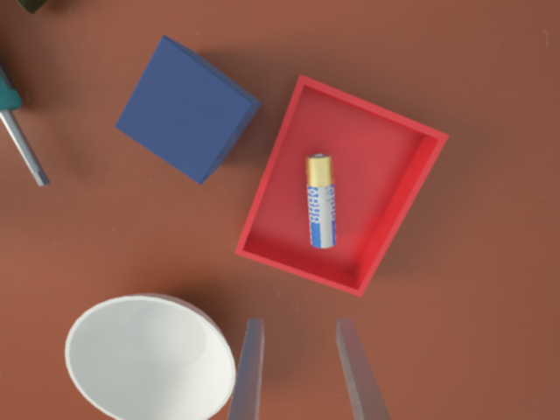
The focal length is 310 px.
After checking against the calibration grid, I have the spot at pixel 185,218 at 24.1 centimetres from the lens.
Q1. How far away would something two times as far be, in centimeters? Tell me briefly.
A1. Going by the figure you gave, it's 48.2 centimetres.

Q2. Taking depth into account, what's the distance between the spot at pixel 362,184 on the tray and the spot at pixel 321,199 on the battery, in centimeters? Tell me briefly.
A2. Straight line: 3.7 centimetres.

